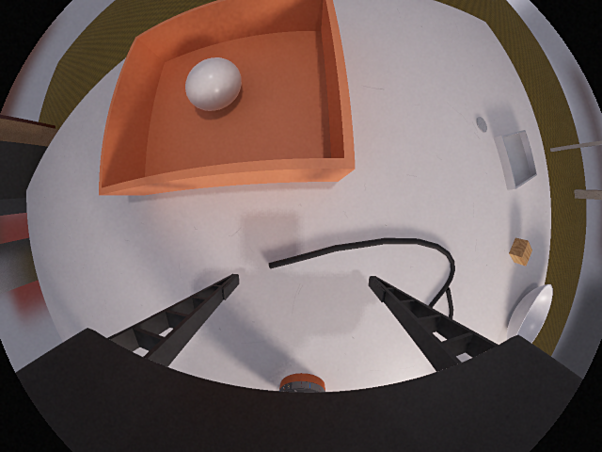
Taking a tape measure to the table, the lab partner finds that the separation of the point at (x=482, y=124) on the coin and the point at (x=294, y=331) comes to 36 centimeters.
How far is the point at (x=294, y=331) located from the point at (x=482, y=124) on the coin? 36 centimeters.
